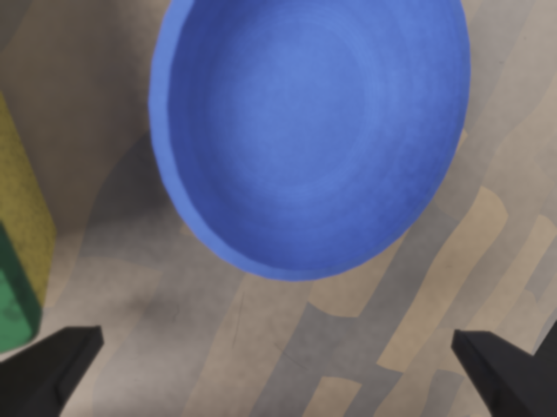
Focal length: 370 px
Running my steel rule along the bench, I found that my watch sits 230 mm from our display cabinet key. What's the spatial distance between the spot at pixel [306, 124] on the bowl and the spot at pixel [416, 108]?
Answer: Around 32 mm.
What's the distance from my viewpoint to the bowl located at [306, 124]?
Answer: Around 101 mm.
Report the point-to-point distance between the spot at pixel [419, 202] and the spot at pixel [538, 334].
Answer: Around 181 mm.
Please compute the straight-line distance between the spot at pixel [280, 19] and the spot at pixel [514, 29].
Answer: Around 94 mm.
